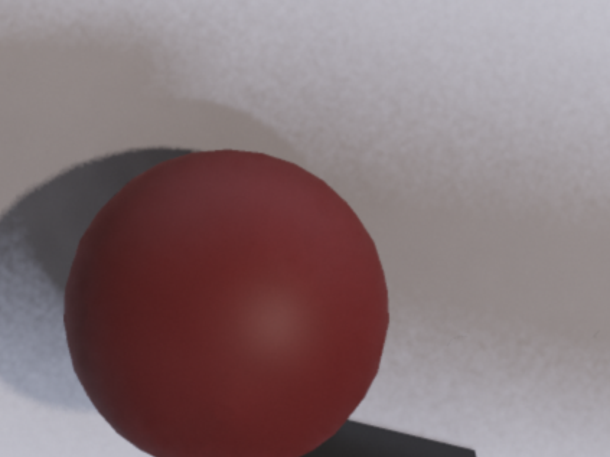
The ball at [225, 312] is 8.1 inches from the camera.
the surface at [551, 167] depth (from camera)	10.6 inches
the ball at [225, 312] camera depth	8.1 inches
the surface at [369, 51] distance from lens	9.9 inches
